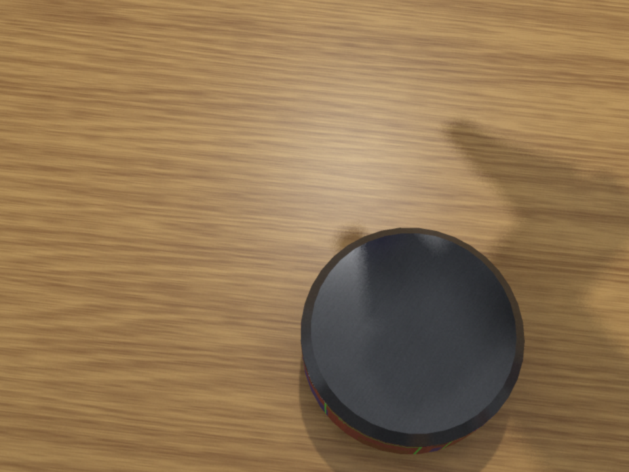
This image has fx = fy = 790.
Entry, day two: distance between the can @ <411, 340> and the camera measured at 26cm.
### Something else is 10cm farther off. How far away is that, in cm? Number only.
36

